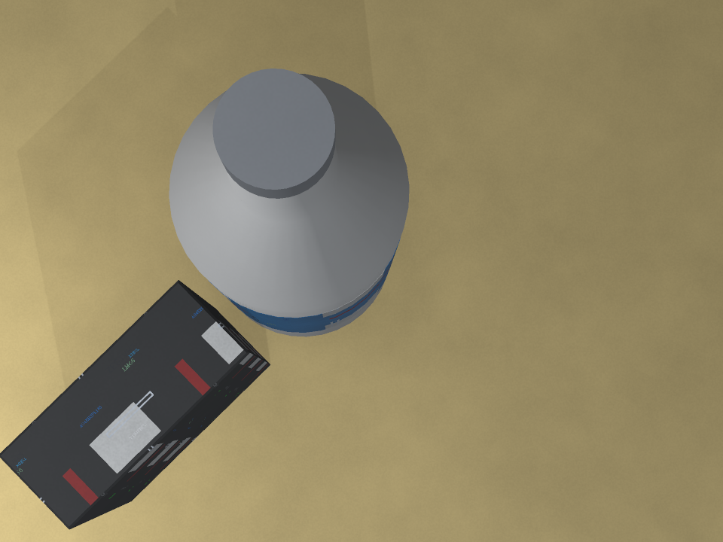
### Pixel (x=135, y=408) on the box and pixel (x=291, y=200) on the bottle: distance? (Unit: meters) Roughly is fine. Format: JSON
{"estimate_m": 0.14}

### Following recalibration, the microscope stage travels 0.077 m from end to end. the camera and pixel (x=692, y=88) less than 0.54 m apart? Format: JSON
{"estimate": false}

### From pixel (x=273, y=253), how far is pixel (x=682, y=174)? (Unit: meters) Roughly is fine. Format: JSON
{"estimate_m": 0.28}

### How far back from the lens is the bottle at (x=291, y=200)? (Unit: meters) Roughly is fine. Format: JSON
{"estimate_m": 0.42}

